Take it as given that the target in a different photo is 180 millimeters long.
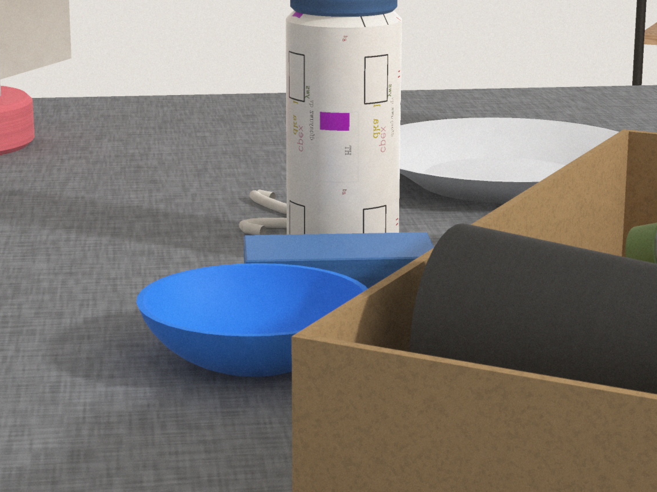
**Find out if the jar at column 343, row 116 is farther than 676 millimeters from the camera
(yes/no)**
Yes.

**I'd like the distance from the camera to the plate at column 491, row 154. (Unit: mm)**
1138 millimeters.

